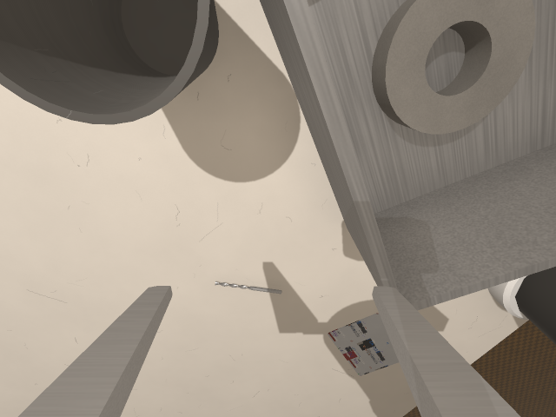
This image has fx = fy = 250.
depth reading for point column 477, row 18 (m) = 0.12
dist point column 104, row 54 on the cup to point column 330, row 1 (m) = 0.11
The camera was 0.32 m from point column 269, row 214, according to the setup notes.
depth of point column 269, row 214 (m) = 0.32
